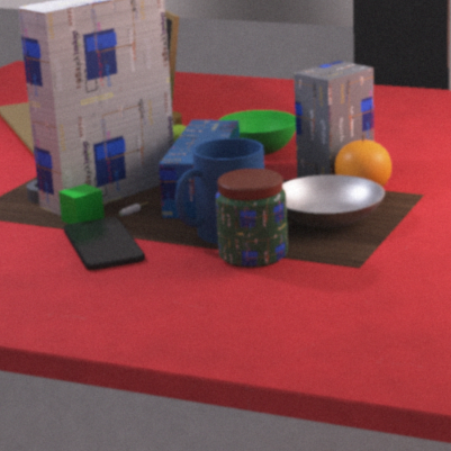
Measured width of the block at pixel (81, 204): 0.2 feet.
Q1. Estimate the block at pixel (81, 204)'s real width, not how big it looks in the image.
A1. 0.2 feet

